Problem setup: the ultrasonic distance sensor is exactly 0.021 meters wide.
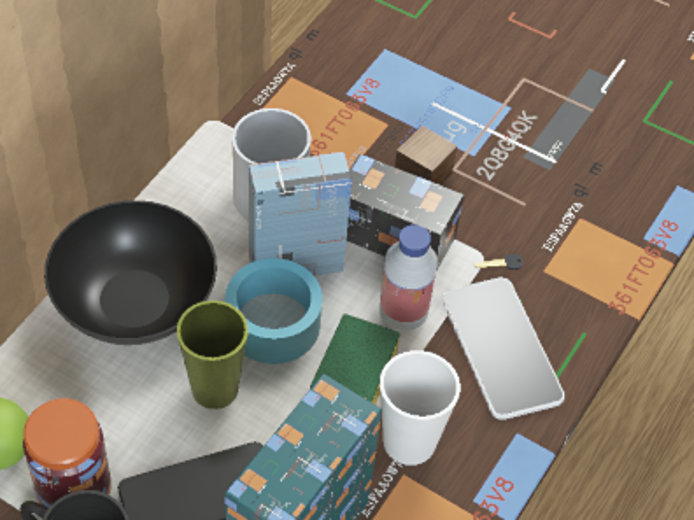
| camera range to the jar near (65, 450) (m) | 1.2 |
